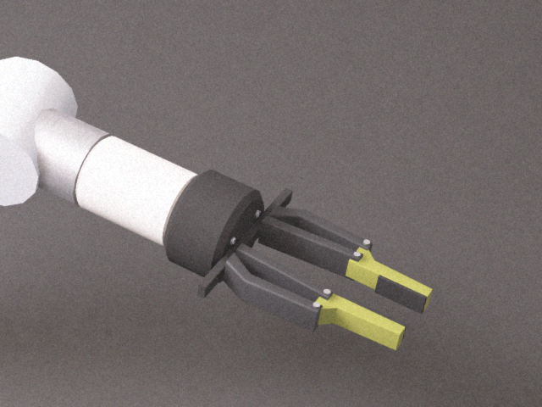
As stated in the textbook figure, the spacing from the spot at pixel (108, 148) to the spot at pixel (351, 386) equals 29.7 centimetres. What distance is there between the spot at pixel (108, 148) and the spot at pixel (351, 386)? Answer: 29.7 centimetres.
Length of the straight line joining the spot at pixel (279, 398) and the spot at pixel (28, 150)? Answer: Approximately 29.5 centimetres.
